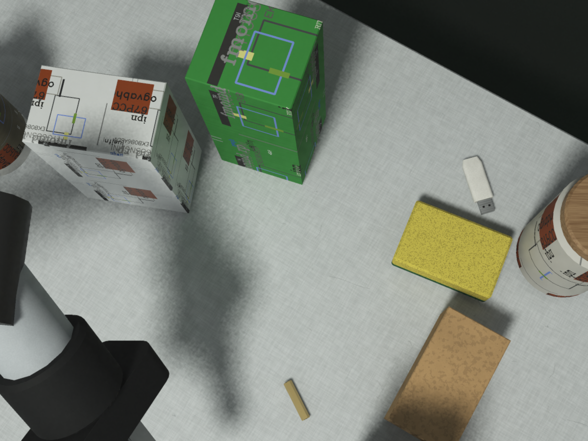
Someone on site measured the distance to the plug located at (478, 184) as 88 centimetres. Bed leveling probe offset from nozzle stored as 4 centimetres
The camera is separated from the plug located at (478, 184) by 88 centimetres.
